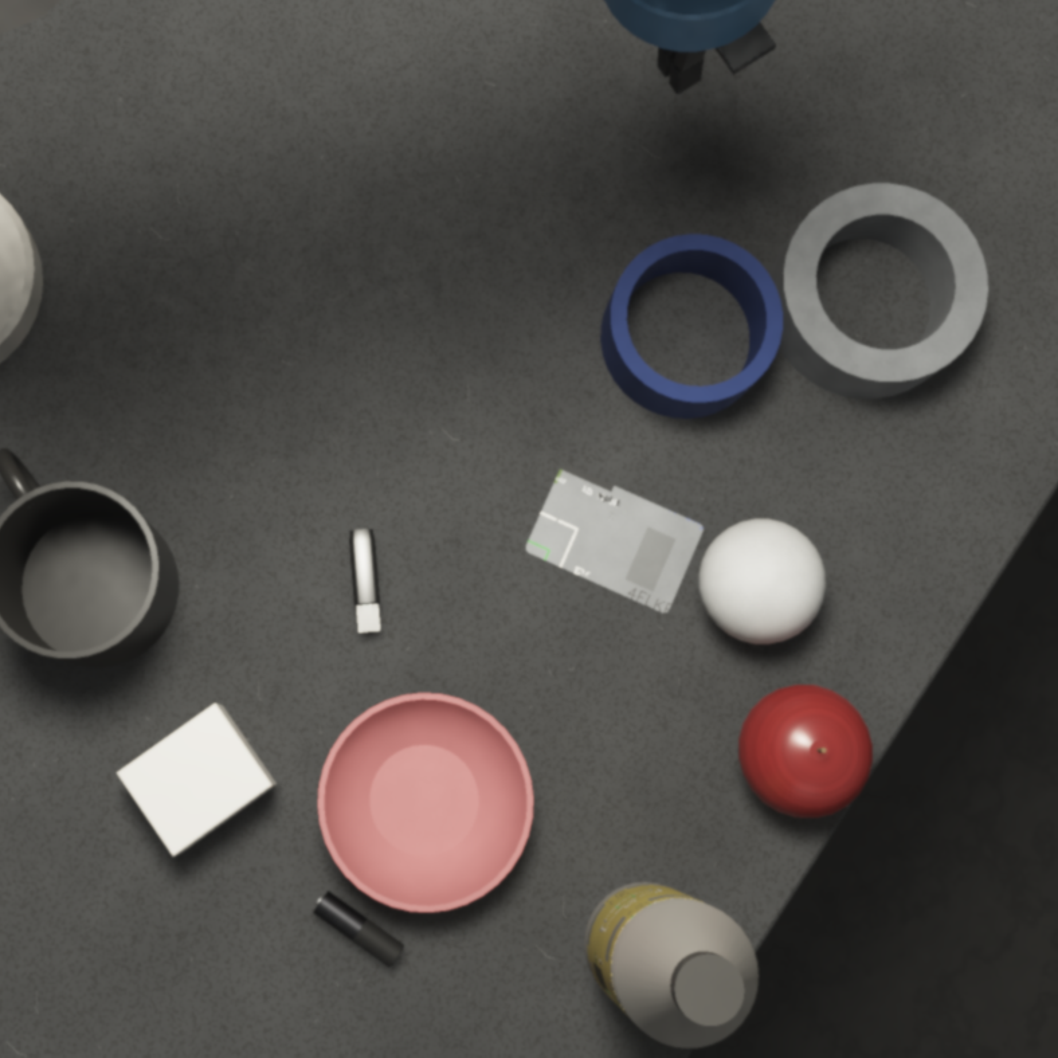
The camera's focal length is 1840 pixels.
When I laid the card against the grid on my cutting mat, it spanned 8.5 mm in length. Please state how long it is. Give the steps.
8.5 mm can't be right, so I'll go by the picture.
Depth ~ 102.3 cm
Endpoints: (544, 507), (685, 570)
Apparent span = sqrt((685 - 544)**2 + (570 - 507)**2) = 154 px
Real span = depth * apparent span / focal length = 102.3 * 154 / 1840 = 8.6 cm
